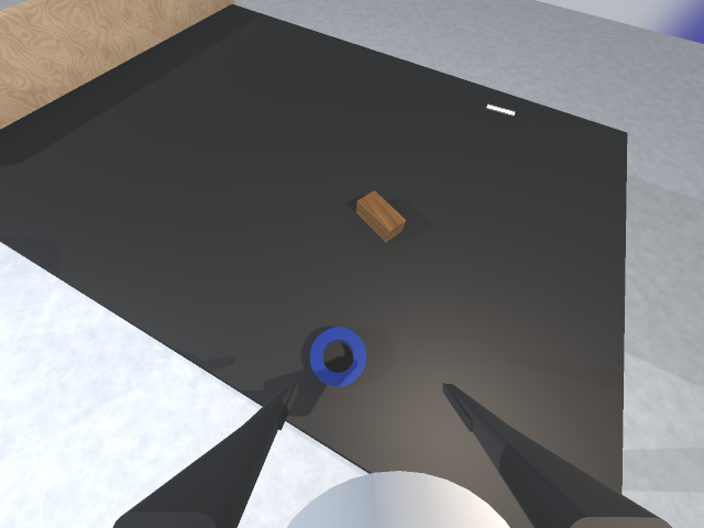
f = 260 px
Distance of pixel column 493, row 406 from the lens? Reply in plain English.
It's 264mm away.
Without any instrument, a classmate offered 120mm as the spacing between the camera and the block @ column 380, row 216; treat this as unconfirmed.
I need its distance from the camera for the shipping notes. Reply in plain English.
About 334mm.
